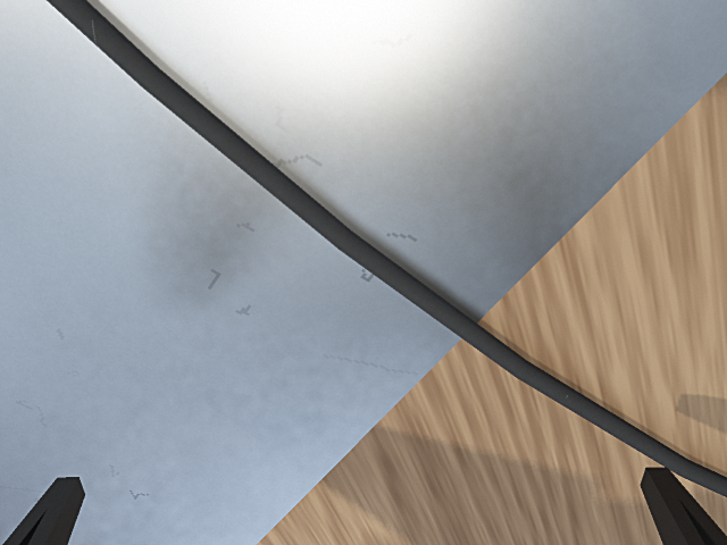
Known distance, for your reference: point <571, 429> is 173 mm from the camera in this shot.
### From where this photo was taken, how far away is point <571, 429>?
173 mm.

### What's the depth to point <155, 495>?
Approximately 195 mm.

